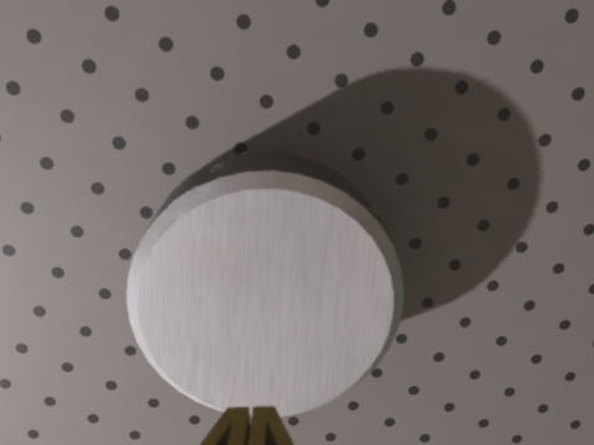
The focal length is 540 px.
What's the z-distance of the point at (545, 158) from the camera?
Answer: 18.7 cm from the camera.
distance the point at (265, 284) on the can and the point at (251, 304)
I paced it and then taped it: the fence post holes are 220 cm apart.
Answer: It's about 0.8 cm.
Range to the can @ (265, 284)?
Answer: Roughly 15.9 cm.
